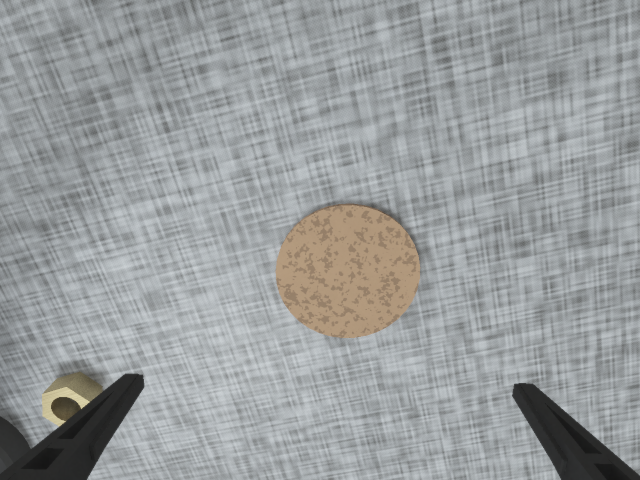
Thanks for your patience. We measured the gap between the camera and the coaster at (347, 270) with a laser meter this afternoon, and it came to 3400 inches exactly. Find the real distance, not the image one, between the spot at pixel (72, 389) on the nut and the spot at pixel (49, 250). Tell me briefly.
Straight line: 3.7 inches.
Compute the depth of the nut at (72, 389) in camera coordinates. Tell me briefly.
The camera is 11.4 inches from the nut at (72, 389).
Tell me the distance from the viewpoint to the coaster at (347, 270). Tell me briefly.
That 3400 inches doesn't fit this picture. I'd estimate 10.7 inches.
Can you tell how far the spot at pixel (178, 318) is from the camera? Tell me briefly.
Looks like 11.3 inches.
